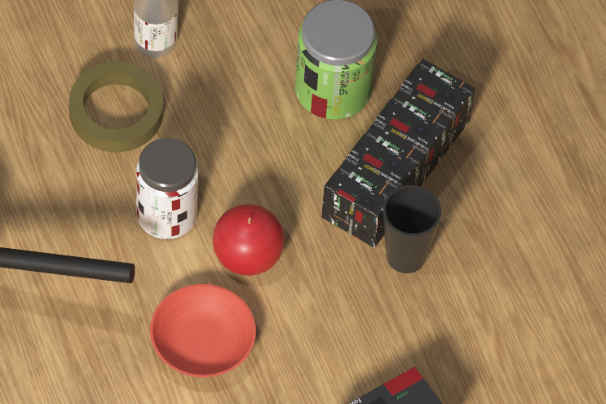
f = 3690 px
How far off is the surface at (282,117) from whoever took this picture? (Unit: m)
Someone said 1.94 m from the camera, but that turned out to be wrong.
4.25
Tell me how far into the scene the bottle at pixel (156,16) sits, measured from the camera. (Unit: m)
4.21
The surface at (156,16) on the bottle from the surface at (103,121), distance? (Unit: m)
0.14
